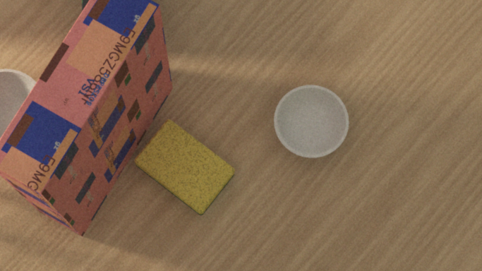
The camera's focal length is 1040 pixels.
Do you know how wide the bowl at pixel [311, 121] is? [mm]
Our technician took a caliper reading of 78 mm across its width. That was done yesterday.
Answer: 78 mm
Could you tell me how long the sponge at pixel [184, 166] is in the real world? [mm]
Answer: 91 mm
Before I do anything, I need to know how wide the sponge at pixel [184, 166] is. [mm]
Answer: 60 mm
